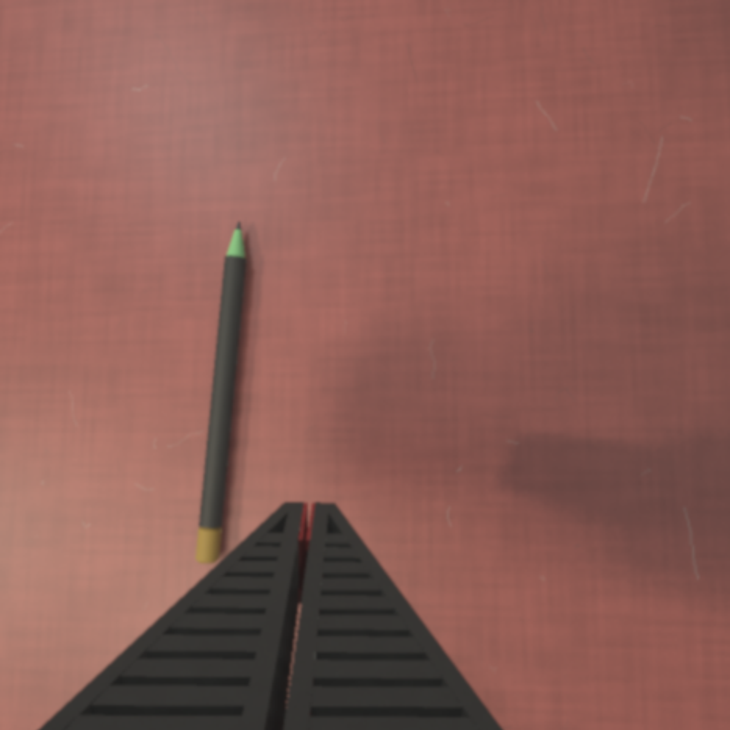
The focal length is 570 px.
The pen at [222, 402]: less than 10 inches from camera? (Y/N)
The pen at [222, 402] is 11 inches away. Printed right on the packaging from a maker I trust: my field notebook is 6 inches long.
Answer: N
